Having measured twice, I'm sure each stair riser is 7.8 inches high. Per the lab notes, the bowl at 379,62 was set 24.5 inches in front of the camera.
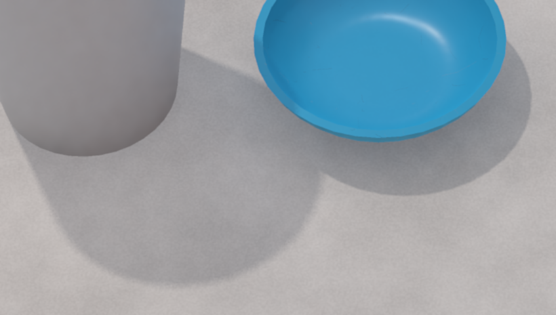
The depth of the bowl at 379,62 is 24.5 inches.
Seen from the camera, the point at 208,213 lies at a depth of 23.5 inches.
